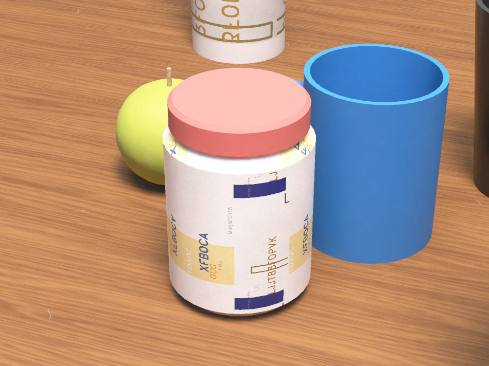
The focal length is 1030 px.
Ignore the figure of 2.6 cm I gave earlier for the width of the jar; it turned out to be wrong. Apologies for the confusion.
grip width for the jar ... 6.7 cm
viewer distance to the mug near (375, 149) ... 48.8 cm
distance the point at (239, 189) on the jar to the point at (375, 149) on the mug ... 8 cm
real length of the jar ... 11.4 cm
